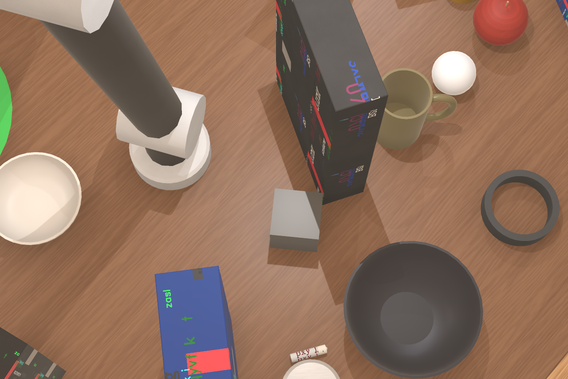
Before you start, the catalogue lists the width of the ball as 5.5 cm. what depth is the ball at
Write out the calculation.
Physical size = 5.5 cm (as stated)
Edge pixels: (431, 73), (475, 73)
Apparent size = 475 − 431 = 44 px
Focal length ≈ 980 px
Depth = focal length × physical size ÷ apparent size = 980 × 5.5 ÷ 44 = 122.5 cm
